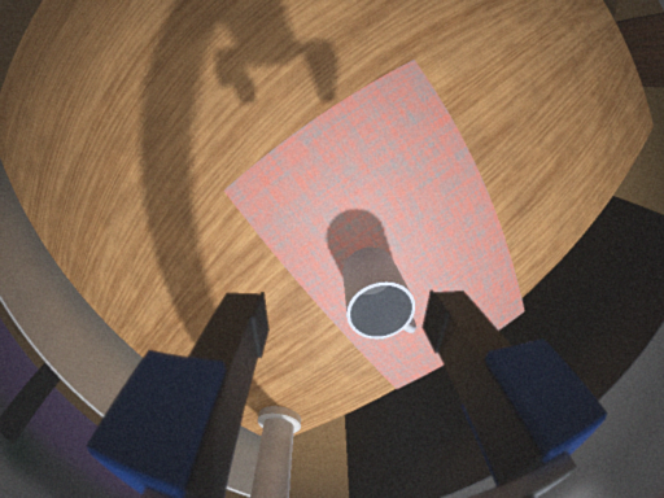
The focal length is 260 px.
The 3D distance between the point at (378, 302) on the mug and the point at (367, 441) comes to 63.6 cm.
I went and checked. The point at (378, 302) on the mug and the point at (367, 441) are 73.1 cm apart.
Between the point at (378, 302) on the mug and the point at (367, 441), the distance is 73.1 cm.
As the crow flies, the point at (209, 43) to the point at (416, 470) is 107.5 cm.
